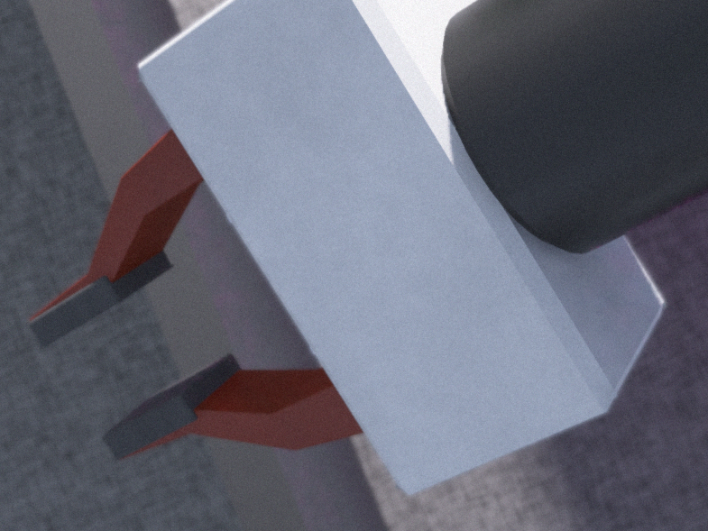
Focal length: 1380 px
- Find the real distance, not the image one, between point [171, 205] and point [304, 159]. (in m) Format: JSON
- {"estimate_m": 0.062}
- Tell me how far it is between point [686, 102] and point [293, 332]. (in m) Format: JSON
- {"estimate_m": 0.786}
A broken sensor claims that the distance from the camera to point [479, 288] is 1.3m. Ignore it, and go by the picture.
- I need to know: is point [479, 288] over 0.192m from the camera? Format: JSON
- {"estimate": true}
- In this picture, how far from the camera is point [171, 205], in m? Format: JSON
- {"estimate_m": 0.333}
